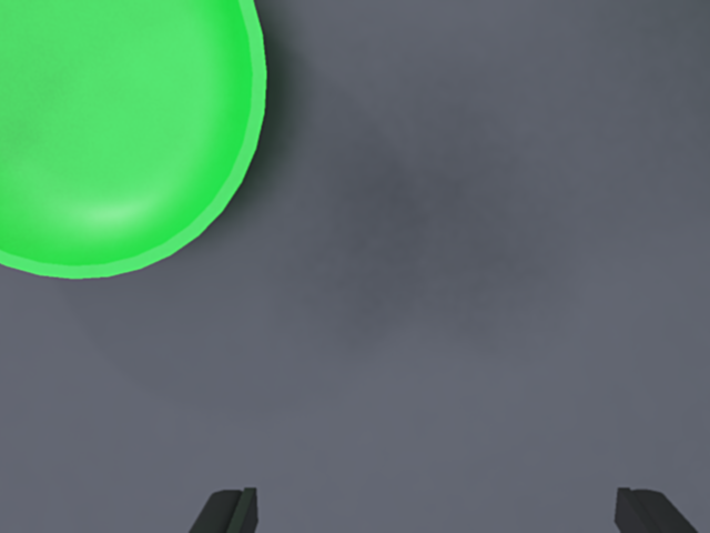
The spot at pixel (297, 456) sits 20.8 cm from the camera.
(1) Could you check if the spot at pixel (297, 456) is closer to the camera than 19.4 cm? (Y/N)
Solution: N.
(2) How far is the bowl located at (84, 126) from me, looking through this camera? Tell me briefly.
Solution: The distance between the lens and the bowl located at (84, 126) is 18.4 cm.
